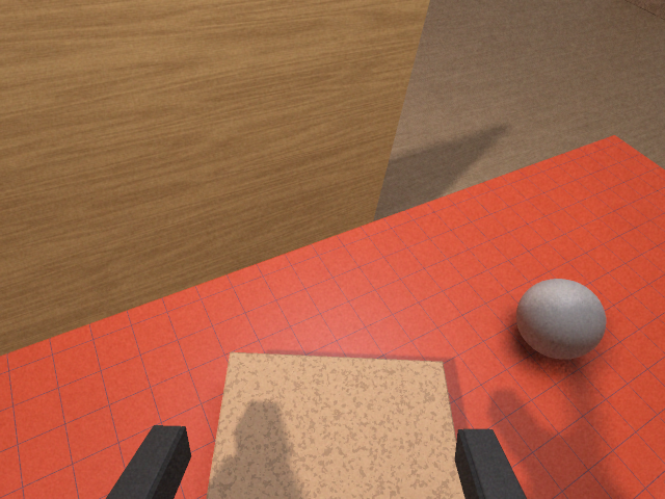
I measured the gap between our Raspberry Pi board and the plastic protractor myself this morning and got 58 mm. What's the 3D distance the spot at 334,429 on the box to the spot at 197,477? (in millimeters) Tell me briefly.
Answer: Around 64 mm.
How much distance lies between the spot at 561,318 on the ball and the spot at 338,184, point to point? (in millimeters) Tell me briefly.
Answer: ~545 mm
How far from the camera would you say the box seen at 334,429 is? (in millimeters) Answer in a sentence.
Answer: It's about 178 mm away.
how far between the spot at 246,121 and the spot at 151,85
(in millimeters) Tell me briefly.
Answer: About 123 mm apart.
